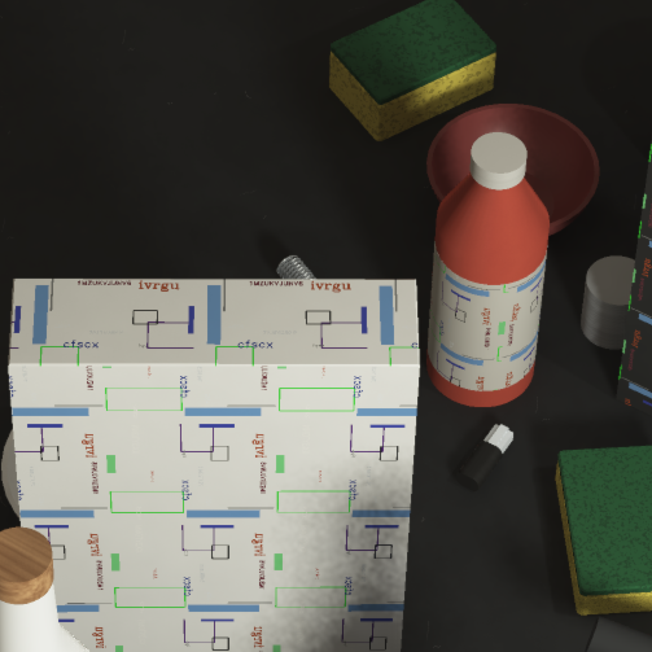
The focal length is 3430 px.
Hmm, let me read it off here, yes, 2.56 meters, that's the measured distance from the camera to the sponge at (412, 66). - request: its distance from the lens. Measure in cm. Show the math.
Distance from the camera = 256.0 cm (your figure)
So the depth is 256.0 cm.
